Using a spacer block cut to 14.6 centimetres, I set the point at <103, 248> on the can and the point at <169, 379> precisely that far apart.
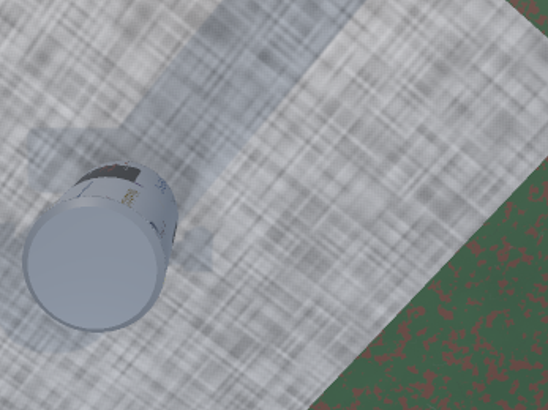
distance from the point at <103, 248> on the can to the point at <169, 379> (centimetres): 14.6
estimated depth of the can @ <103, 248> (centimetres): 25.8
